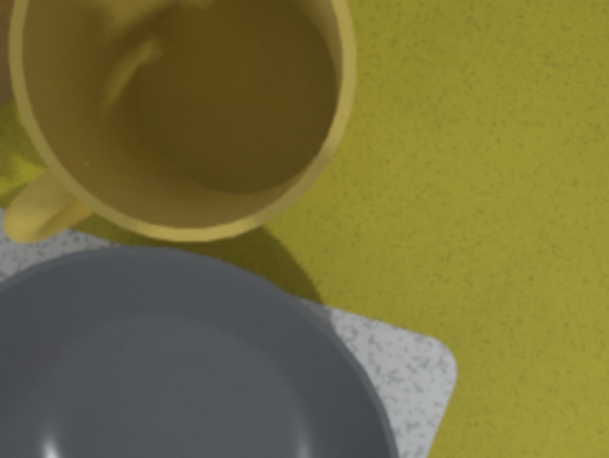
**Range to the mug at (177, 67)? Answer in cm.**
23.4cm

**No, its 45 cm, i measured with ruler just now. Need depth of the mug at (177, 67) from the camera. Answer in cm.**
45cm

